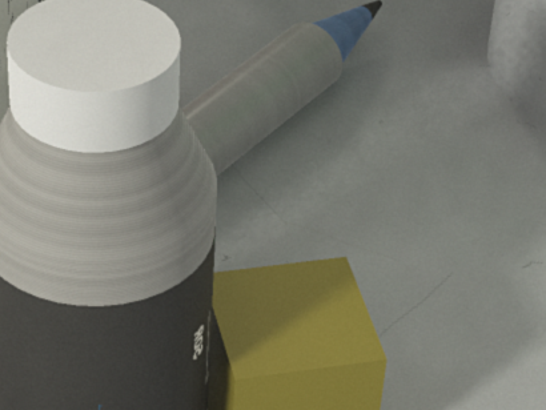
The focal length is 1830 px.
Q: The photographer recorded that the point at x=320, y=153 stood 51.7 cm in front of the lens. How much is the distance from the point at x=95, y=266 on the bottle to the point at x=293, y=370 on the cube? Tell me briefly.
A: It comes to 6.4 cm.
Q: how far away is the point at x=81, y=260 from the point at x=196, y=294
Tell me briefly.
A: It comes to 3.2 cm.
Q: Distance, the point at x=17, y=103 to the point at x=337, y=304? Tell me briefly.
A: I get 10.2 cm.
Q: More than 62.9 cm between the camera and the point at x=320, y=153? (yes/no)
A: No
